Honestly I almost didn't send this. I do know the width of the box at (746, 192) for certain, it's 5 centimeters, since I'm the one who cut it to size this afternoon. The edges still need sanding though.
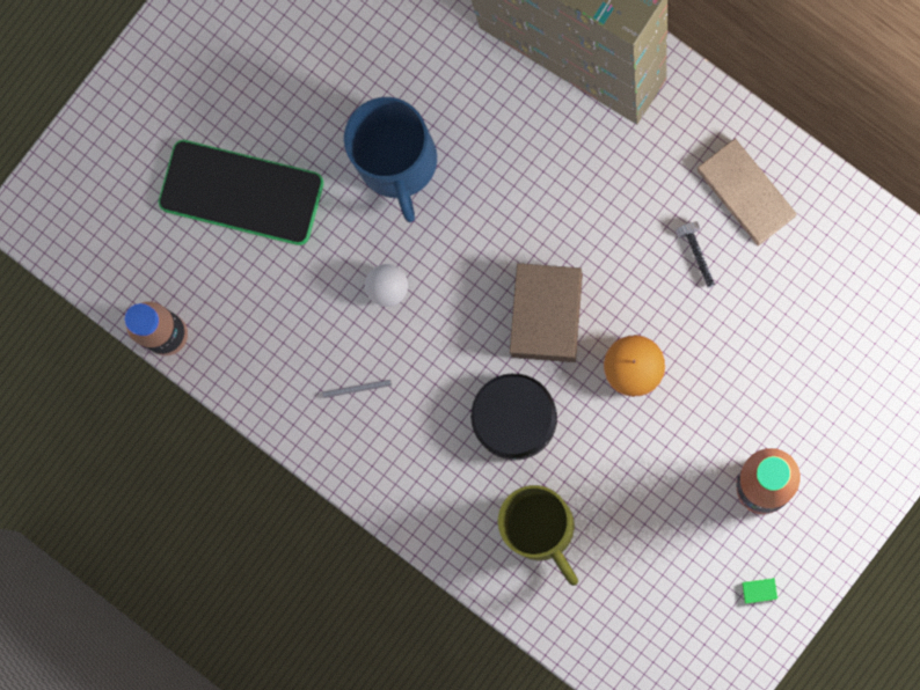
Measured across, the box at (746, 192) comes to 5 centimeters.
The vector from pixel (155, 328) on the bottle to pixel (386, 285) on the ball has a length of 22 centimeters.
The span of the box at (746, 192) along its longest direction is 10 centimeters.
